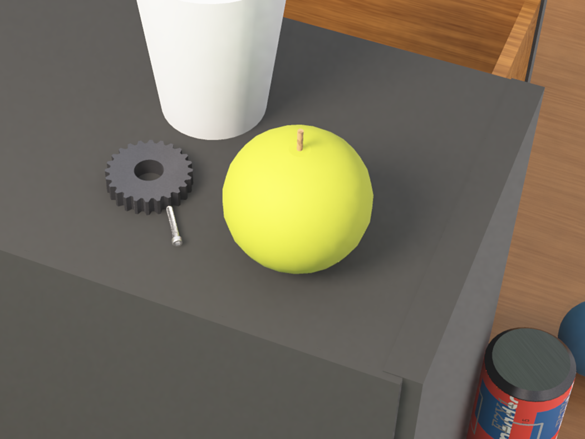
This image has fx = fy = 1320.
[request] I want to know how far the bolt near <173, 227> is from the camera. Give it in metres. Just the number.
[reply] 0.58
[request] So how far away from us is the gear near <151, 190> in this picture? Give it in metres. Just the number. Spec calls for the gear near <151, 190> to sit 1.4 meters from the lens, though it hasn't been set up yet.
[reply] 0.59
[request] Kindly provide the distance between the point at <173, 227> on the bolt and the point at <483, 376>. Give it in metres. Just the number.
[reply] 0.26
